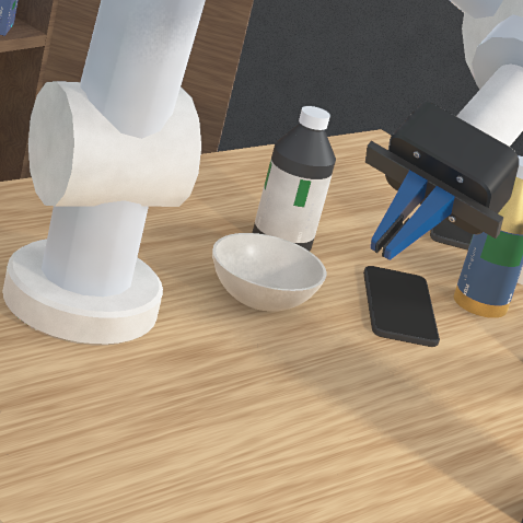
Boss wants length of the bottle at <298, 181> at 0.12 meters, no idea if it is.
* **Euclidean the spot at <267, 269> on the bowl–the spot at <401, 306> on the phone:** 0.14 meters.
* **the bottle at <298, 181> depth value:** 1.63 meters.
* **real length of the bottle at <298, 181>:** 0.14 meters.
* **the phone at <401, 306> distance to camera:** 1.6 meters.
